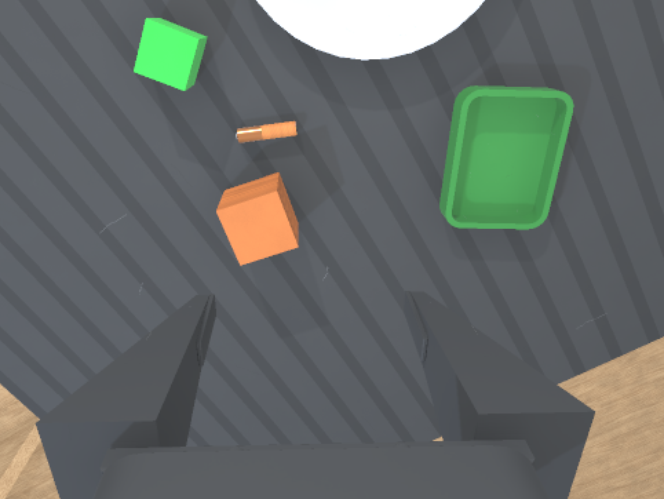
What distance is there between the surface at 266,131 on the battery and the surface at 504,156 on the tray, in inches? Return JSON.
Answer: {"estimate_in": 7}
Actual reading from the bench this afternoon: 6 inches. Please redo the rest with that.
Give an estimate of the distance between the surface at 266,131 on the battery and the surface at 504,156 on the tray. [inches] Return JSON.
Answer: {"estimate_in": 6}
